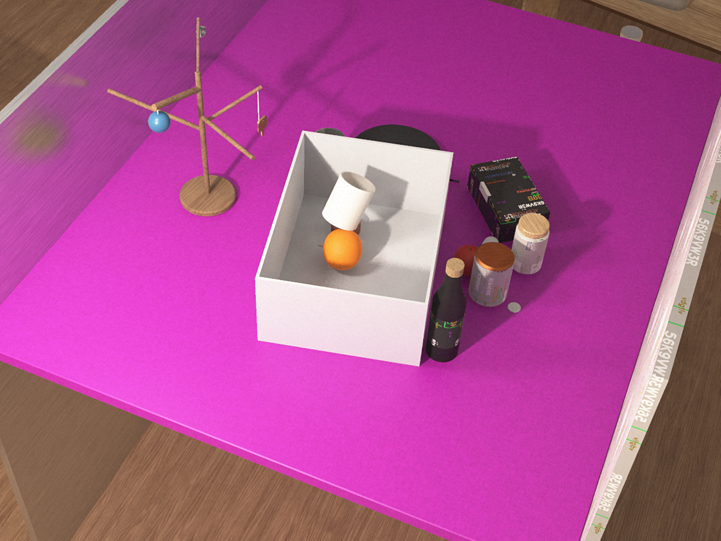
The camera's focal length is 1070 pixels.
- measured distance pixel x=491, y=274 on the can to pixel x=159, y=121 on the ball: 0.66 m
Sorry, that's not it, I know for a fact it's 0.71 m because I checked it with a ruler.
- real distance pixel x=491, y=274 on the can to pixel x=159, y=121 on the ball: 0.71 m
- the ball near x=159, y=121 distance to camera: 2.06 m
